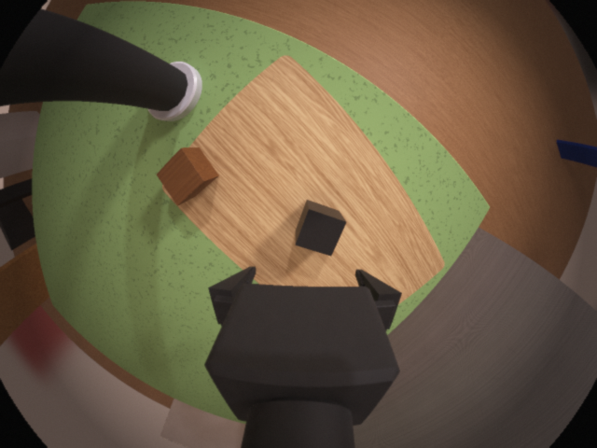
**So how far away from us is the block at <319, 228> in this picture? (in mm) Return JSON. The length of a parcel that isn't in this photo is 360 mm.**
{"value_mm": 247}

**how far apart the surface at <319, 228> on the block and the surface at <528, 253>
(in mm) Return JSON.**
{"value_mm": 2433}

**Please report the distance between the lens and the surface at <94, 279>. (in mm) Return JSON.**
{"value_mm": 345}

